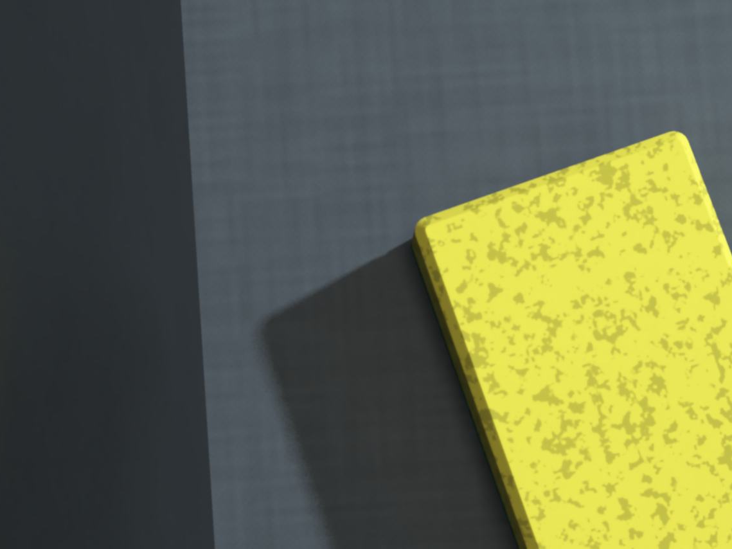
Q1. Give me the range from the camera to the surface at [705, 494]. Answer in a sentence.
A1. That's 19.7 cm.

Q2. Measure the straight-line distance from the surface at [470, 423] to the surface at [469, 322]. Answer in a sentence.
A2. My estimate is 3.7 cm.

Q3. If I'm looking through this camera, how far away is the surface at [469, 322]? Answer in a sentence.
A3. It's about 20 cm away.

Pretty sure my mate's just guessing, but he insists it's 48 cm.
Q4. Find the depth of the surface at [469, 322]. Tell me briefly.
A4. Estimated at 20 cm.

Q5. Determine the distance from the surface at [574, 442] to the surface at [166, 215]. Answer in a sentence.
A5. The distance is about 9.1 cm.

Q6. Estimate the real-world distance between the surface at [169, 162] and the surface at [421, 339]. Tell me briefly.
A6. Close to 6.8 cm.

